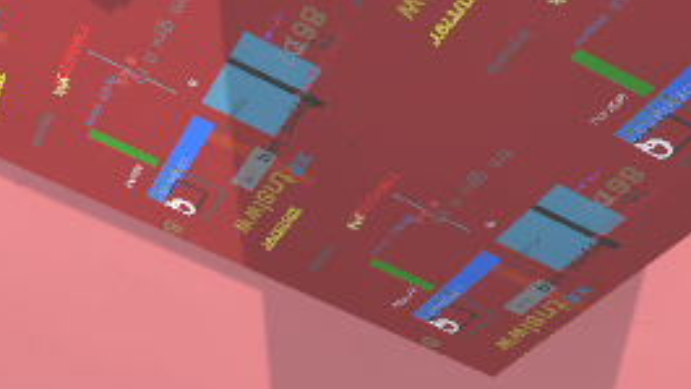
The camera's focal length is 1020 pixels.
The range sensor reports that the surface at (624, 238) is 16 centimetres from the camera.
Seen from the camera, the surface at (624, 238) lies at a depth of 16 centimetres.
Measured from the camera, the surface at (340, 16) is 13.6 centimetres away.
